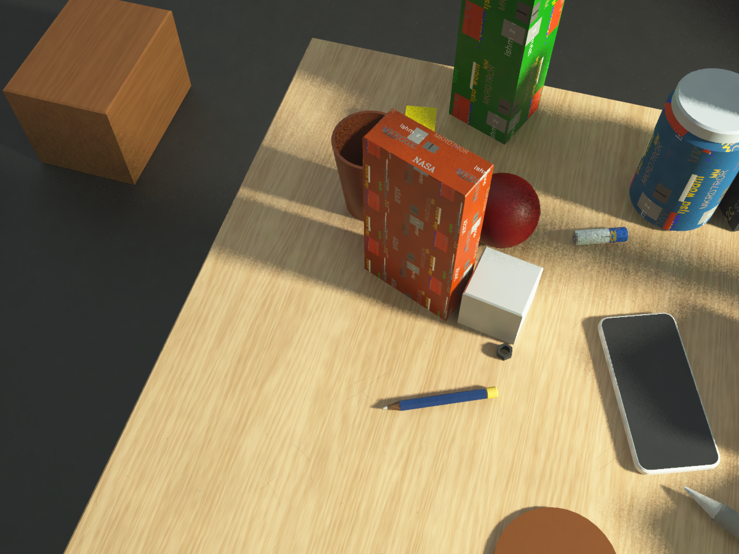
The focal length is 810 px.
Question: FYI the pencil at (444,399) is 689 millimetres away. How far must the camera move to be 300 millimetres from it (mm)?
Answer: 389 millimetres.

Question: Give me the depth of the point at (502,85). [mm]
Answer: 789 millimetres.

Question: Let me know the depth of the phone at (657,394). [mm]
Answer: 691 millimetres.

